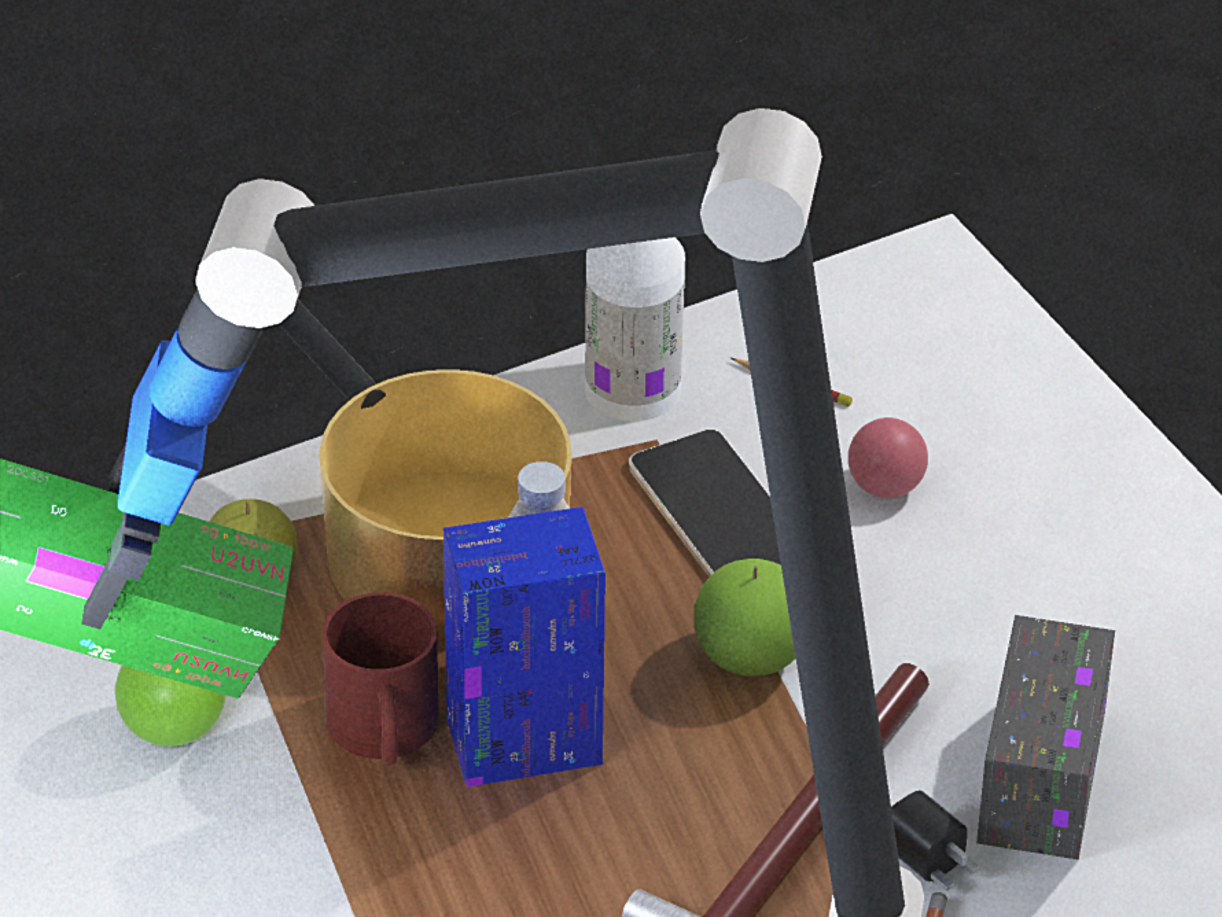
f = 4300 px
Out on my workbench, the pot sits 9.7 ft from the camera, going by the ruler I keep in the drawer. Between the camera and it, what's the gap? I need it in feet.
I'll go with the given 9.7 ft.
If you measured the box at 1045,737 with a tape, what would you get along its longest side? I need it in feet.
0.5 ft end to end.
